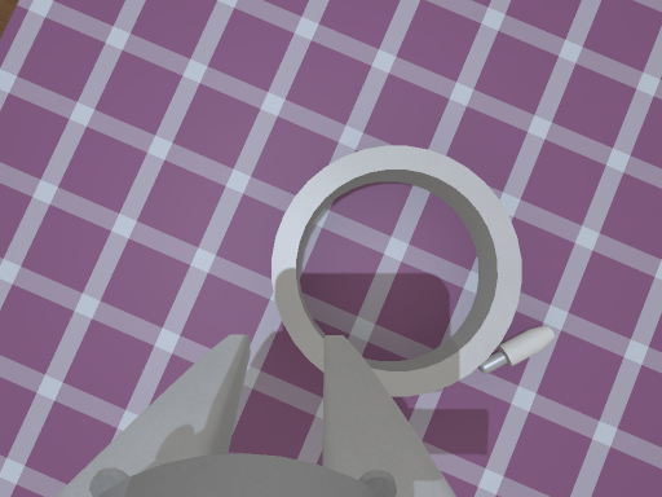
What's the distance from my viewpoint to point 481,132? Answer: approx. 222mm
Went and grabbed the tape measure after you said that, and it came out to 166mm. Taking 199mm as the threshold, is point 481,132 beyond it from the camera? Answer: nope
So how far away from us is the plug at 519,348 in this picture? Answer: approx. 155mm
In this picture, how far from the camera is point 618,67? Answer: approx. 168mm
